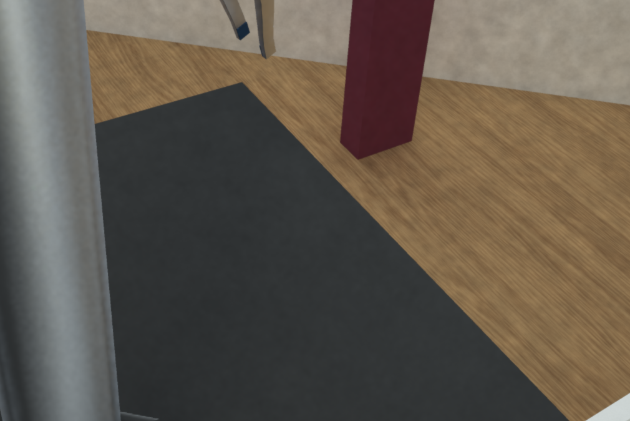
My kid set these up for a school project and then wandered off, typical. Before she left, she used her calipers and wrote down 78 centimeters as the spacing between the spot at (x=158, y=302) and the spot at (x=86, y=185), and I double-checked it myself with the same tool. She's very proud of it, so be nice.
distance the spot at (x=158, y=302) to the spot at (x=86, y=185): 78 centimeters
